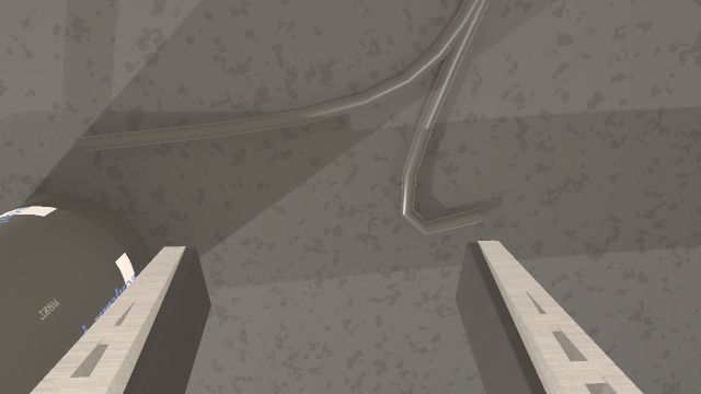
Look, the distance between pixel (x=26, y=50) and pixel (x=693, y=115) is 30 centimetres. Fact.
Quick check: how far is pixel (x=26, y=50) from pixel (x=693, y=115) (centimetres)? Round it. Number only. 30
